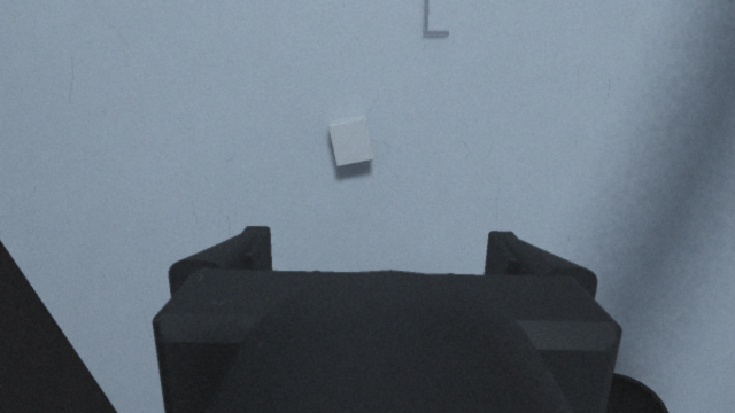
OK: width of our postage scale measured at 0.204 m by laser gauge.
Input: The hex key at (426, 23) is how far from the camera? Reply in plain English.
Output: That's 0.273 m.
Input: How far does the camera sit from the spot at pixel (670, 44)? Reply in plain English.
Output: It's roughly 0.288 m from the lens.
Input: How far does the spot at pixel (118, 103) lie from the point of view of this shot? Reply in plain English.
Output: The spot at pixel (118, 103) sits about 0.281 m away.
